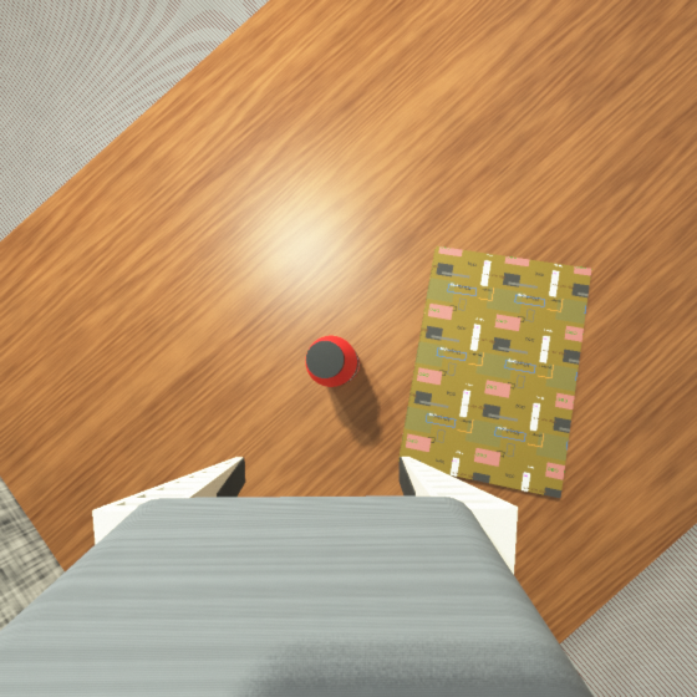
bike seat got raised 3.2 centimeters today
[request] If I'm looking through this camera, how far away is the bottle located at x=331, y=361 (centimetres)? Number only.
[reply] 23.9
